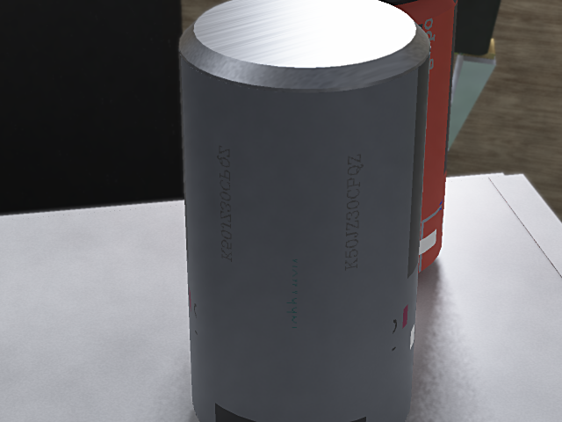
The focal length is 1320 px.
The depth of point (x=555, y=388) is 16.2 inches.
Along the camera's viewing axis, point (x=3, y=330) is 17.3 inches out.
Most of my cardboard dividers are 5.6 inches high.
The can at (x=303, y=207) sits 13.1 inches from the camera.
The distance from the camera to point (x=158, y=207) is 20.4 inches.
